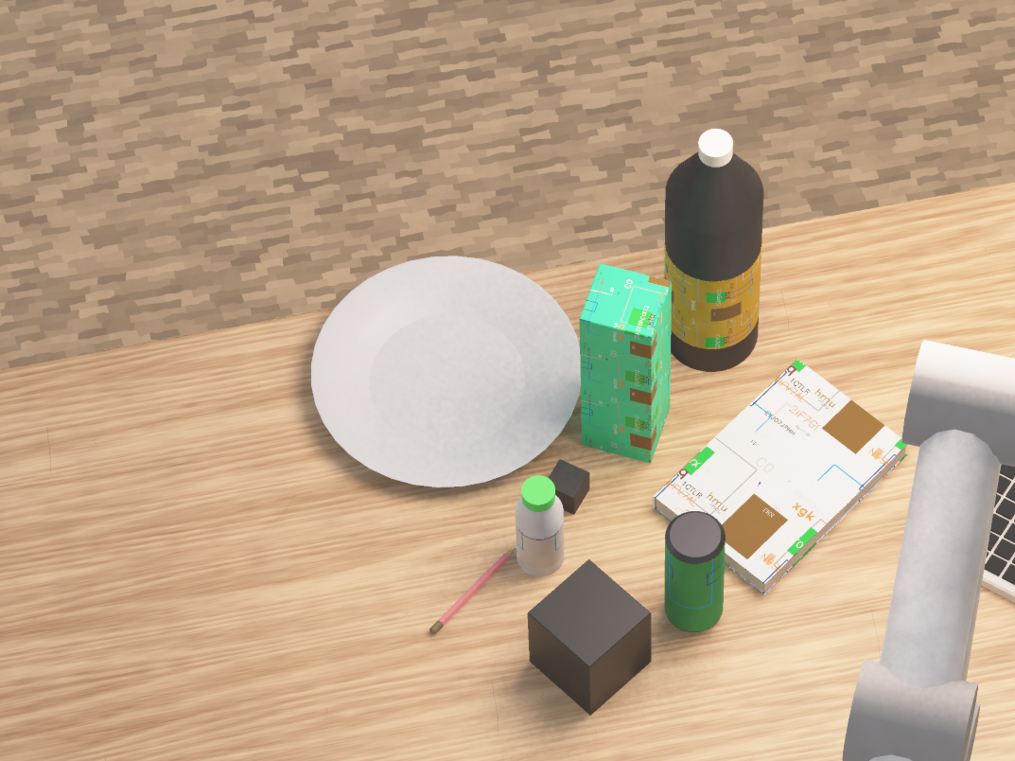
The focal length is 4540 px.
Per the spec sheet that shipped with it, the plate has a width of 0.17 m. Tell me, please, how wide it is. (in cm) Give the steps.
Actual size = 17.0 cm, as given
Answer: 17.0 cm
